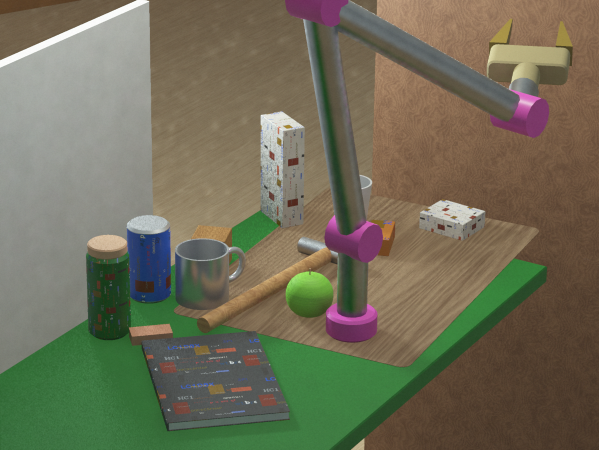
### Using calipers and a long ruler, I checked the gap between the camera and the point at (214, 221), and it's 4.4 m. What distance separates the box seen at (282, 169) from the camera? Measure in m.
Approx. 2.81 m.

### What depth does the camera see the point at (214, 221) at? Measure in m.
4.4 m.

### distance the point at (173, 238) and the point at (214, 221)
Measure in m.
Approx. 0.12 m.

